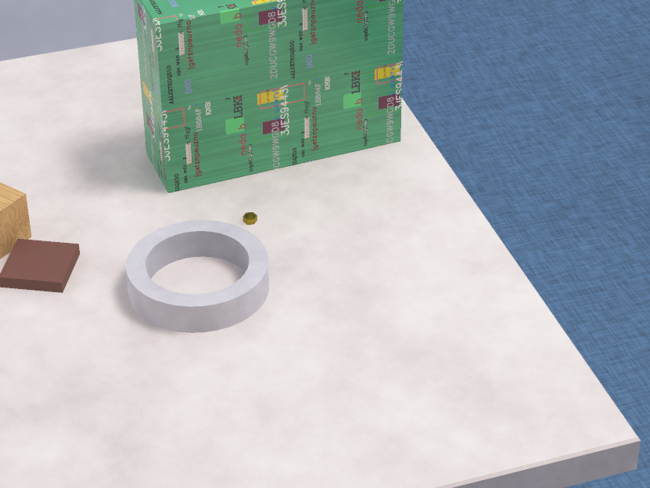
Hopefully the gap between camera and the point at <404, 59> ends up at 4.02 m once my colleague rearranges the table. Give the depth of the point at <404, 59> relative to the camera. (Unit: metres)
3.35 m
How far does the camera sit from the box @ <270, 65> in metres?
1.36 m
